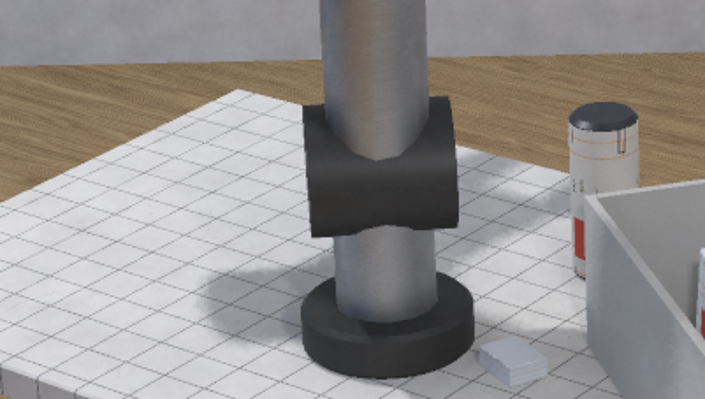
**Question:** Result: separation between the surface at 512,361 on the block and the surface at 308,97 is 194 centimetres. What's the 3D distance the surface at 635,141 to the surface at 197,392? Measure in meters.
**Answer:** around 0.28 m

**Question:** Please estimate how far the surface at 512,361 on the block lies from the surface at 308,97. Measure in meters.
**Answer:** 1.94 m

